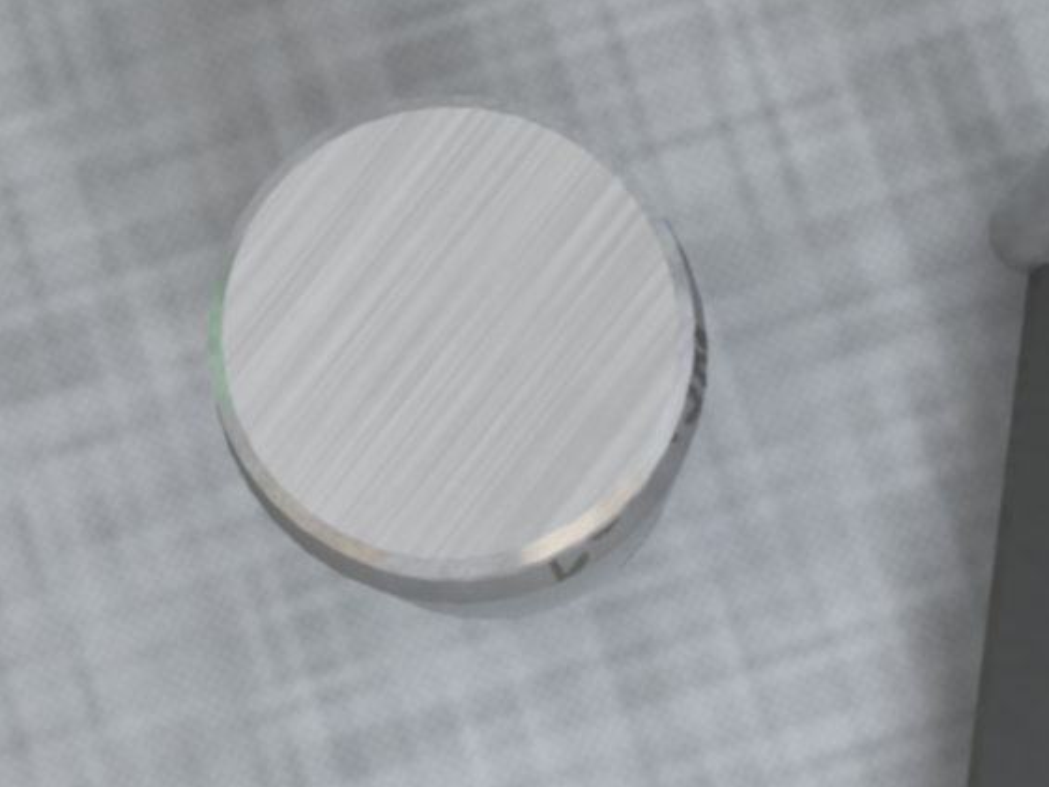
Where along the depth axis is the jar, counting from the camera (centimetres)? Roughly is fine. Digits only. 26
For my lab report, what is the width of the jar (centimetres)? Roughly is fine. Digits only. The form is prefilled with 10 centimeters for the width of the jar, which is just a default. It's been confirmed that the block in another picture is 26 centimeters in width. 6
